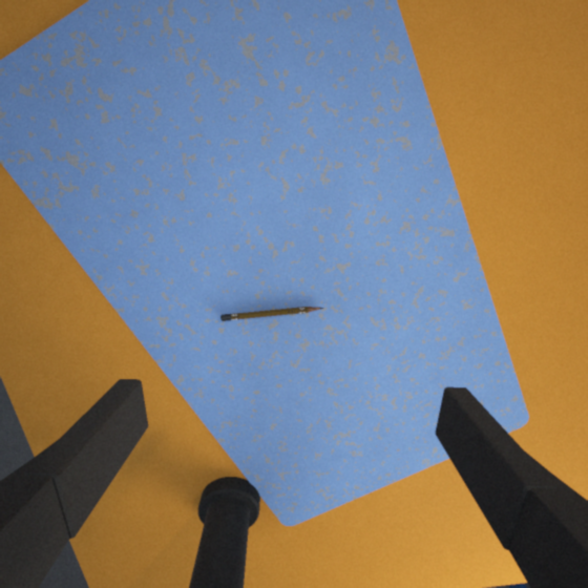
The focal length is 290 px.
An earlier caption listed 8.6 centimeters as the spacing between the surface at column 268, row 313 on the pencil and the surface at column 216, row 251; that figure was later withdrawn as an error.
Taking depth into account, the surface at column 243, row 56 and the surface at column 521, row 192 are 33.2 centimeters apart.
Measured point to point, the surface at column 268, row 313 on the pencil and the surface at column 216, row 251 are 9.3 centimeters apart.
